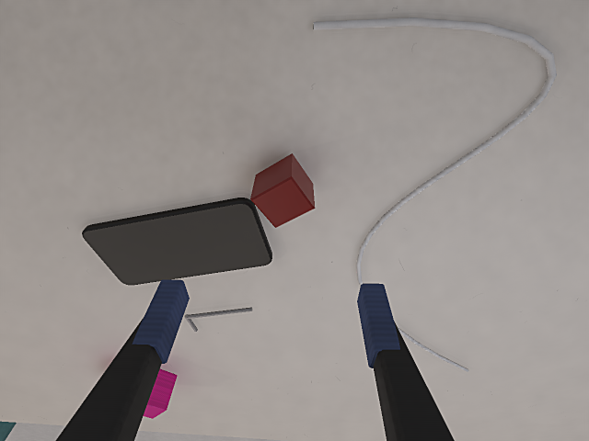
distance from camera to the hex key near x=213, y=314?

0.346 metres

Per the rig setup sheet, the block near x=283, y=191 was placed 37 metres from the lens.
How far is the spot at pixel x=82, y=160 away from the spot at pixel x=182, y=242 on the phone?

0.099 metres

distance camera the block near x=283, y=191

Roughly 0.204 metres. The 37 metres figure must have the wrong number or unit.

